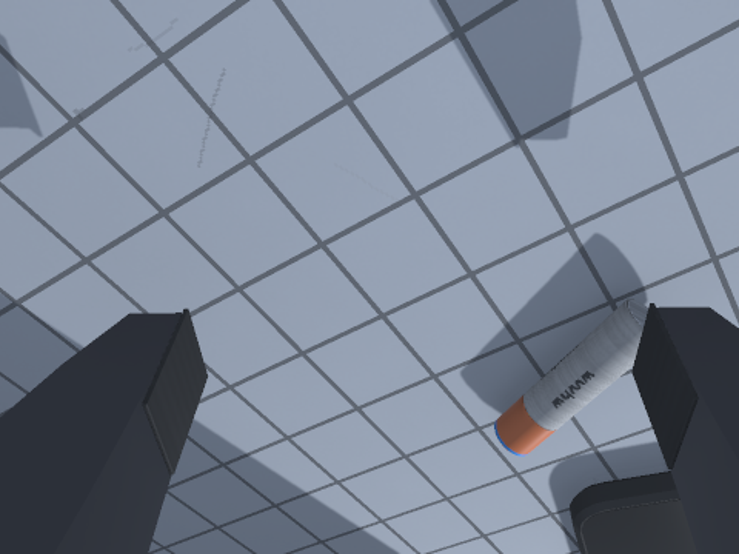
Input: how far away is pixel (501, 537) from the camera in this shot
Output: It's about 184 mm away.
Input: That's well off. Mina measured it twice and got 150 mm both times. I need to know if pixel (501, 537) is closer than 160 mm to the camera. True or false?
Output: true
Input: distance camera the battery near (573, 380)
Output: Depth: 107 mm.
